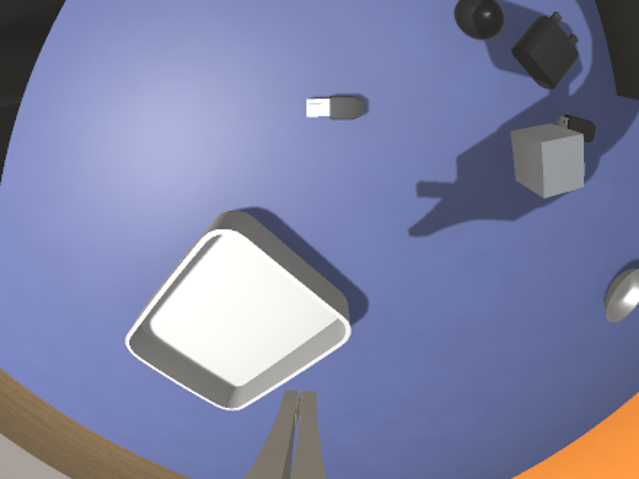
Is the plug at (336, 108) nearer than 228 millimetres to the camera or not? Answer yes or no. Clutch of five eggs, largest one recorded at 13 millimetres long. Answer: Yes.
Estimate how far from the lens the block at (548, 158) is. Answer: 180 millimetres.
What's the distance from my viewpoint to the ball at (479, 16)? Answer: 150 millimetres.
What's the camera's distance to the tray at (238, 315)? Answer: 282 millimetres.
